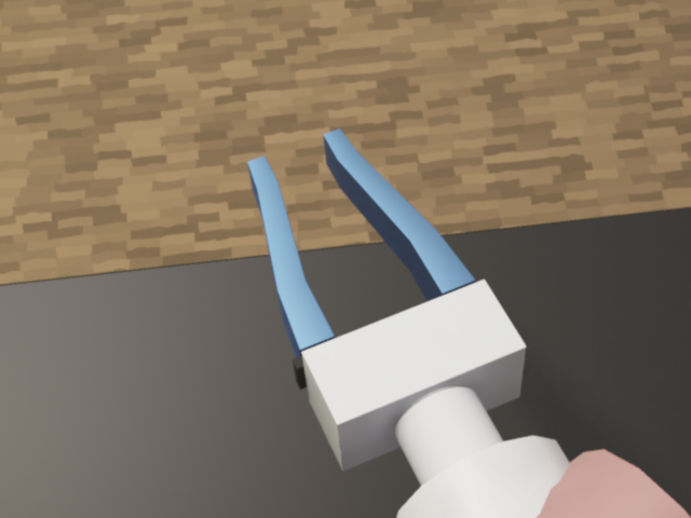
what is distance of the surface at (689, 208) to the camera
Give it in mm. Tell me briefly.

Maybe 849 mm.

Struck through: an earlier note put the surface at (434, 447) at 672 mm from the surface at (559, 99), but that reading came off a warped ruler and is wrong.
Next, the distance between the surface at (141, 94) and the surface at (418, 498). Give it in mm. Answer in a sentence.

That's roughly 1325 mm.

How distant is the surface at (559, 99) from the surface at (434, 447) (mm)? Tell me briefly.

Just about 1297 mm.

